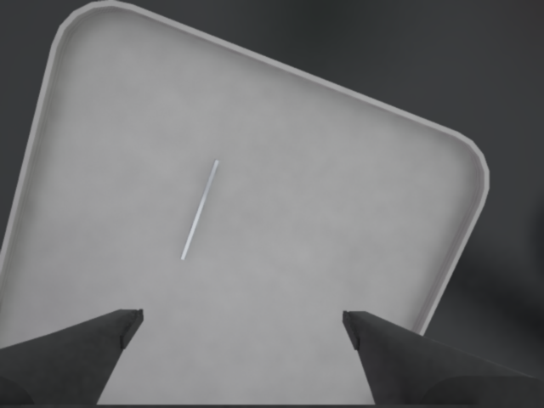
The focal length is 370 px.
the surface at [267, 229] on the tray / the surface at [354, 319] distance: 13.5 cm
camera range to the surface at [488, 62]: 23.2 cm
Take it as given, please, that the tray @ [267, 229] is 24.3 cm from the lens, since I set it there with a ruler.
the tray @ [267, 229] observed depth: 24.3 cm
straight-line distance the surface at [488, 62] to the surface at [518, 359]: 21.5 cm
